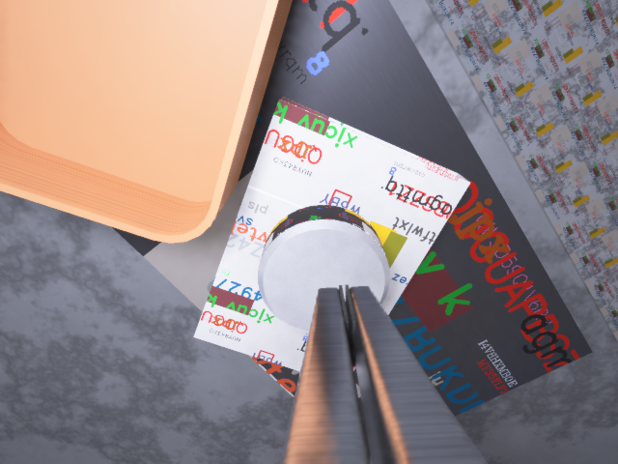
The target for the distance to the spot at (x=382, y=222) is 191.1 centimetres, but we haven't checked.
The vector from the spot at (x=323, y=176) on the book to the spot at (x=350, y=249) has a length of 5.2 centimetres.
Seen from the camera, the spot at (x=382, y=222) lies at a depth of 25.2 centimetres.
